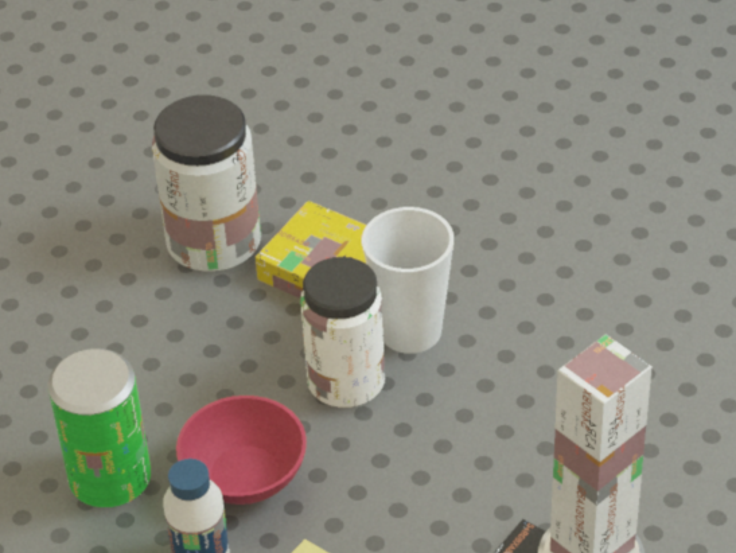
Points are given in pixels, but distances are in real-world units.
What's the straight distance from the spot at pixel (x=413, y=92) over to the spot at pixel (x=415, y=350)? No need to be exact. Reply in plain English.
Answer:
I'd say 0.3 m.
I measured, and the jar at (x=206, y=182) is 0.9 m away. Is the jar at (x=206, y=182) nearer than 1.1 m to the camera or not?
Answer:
yes
